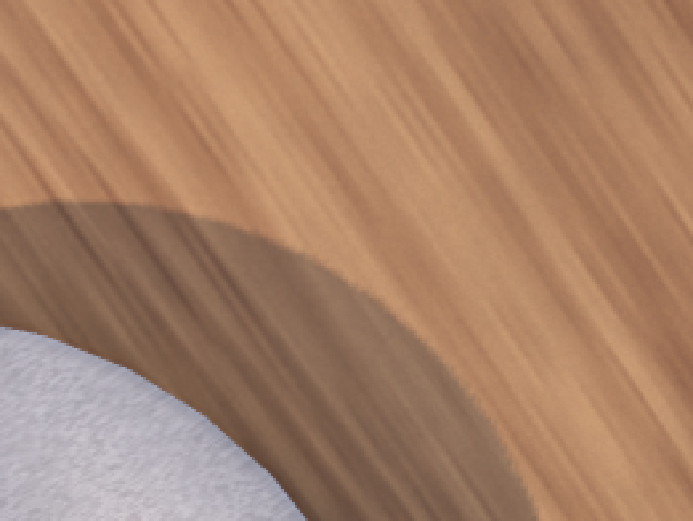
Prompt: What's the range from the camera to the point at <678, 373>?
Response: Its depth is about 0.293 meters.

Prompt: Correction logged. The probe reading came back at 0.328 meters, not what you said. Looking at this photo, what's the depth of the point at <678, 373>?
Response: It's 0.328 meters, as stated.

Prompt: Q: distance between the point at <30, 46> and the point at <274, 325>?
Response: I get 0.094 meters.

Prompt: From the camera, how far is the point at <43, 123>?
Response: The depth is 0.303 meters.

